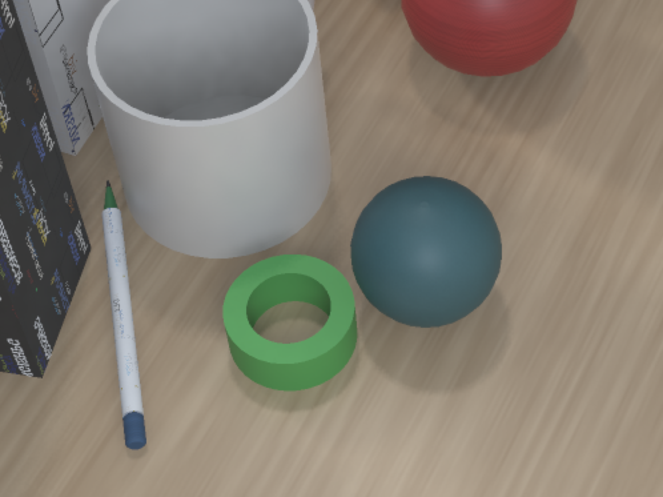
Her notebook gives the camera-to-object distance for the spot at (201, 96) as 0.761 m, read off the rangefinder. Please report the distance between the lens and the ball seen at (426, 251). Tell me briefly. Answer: The range from the camera to the ball seen at (426, 251) is 0.634 m.
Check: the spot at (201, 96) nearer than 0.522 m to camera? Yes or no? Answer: No
